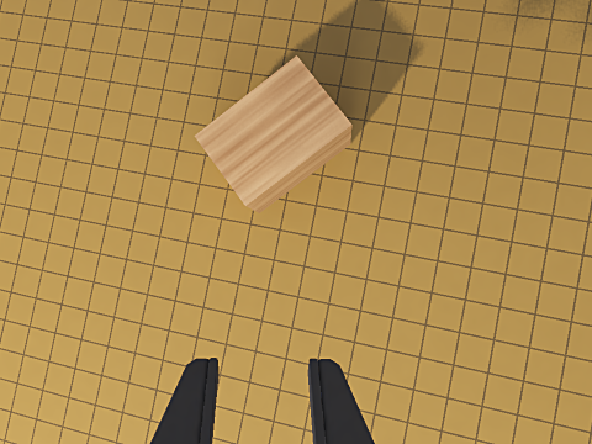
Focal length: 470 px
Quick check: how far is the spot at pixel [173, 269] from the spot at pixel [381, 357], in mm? About 96 millimetres, straight-line.
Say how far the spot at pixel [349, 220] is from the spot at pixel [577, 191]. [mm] About 89 millimetres, straight-line.
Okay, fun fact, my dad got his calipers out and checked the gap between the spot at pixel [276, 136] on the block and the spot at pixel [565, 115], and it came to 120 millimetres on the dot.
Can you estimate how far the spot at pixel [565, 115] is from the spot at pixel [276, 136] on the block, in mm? 120 millimetres
